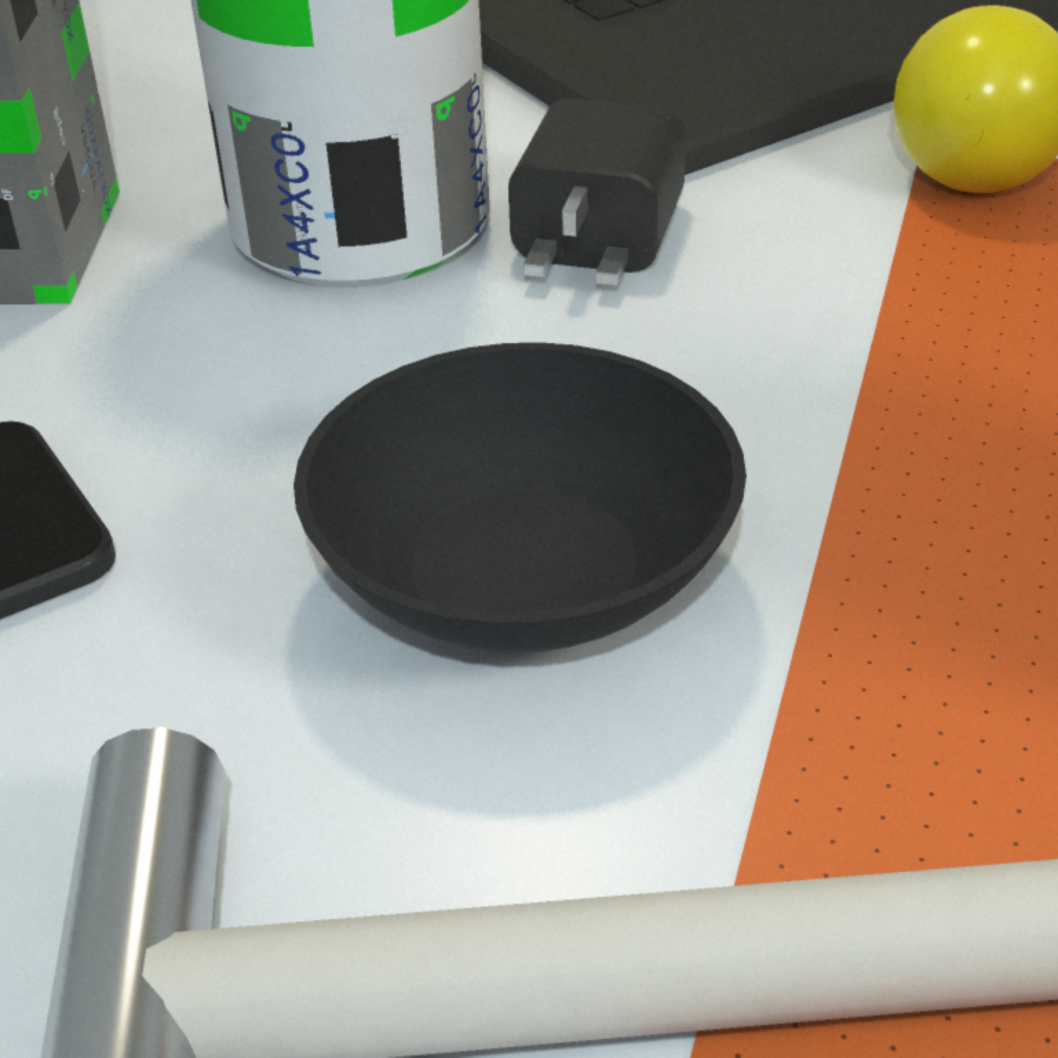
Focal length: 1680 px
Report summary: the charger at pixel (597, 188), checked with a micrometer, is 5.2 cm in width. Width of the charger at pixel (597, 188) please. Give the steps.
True size = 5.2 cm (your figure)
There's nothing to calculate: the width is 5.2 cm.
